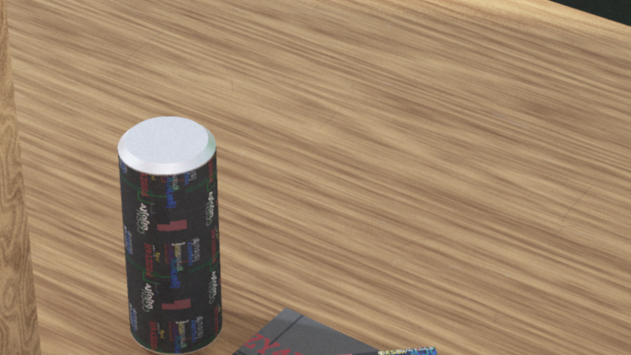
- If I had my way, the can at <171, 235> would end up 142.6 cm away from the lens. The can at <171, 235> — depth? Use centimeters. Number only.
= 112.7
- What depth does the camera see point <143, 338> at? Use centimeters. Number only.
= 117.8
